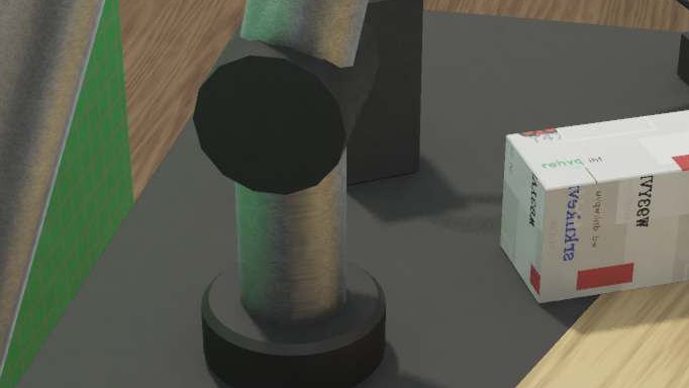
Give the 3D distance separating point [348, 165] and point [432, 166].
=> roughly 0.06 m
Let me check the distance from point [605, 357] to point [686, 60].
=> roughly 0.321 m
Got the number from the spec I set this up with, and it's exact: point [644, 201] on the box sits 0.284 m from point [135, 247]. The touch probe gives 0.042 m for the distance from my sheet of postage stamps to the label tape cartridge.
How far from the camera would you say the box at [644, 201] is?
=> roughly 0.923 m
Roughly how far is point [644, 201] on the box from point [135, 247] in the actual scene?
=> 0.284 m
